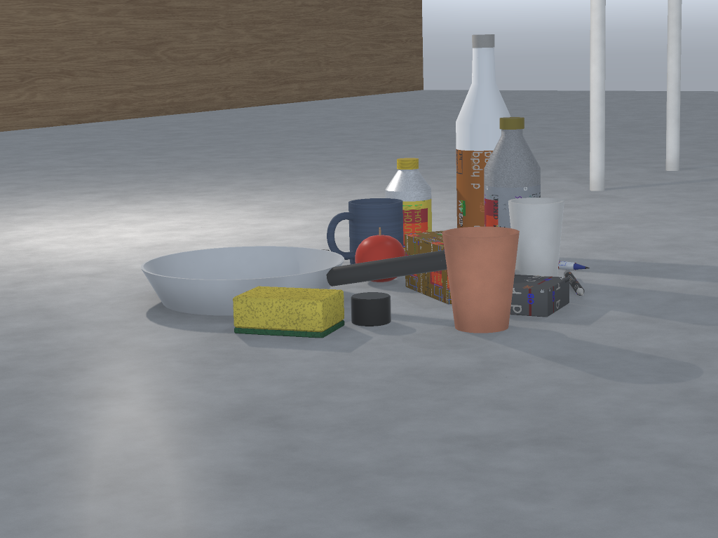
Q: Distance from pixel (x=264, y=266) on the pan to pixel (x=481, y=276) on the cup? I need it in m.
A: 0.41 m
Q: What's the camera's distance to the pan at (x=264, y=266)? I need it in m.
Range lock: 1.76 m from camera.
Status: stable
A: 1.76 m
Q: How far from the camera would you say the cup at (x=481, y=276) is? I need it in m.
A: 1.43 m
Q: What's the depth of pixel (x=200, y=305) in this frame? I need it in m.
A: 1.57 m
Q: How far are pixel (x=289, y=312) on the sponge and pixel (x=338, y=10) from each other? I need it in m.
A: 4.92 m
